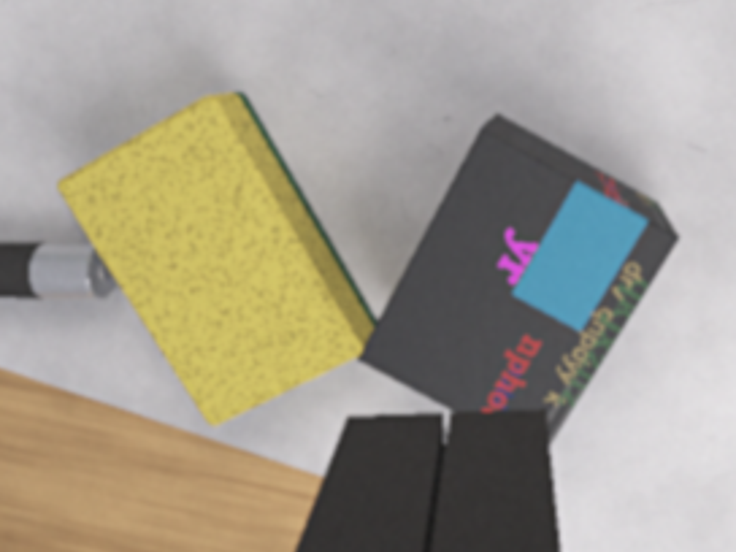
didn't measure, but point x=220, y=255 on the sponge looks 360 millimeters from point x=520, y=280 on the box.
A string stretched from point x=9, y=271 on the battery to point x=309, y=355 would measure 115 millimeters.
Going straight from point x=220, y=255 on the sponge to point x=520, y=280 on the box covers 108 millimeters.
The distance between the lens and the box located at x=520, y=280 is 230 millimeters.
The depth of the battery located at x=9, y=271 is 312 millimeters.
